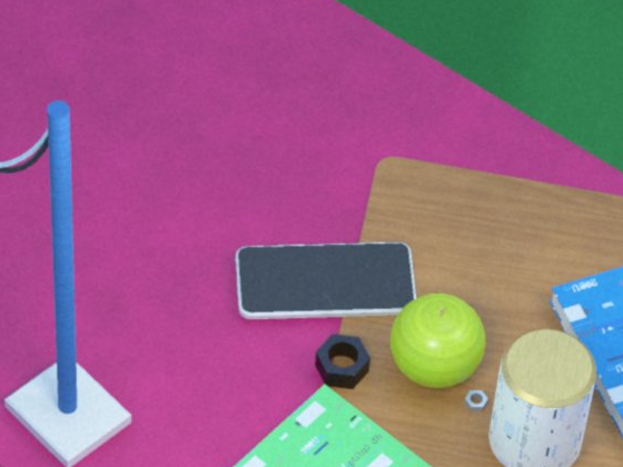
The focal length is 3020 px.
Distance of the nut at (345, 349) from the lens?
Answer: About 8.1 feet
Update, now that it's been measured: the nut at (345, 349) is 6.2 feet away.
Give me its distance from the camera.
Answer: 6.2 feet
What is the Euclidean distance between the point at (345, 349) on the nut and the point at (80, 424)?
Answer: About 0.6 feet
